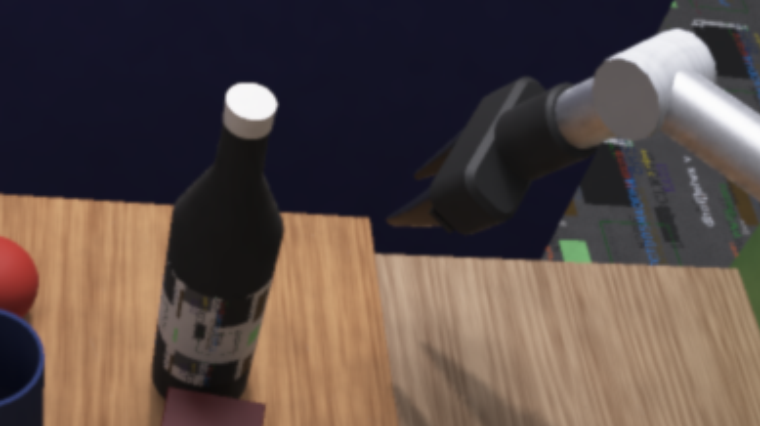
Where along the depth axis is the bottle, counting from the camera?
~32.5 inches
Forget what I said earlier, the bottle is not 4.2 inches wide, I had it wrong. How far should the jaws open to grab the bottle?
~2.9 inches
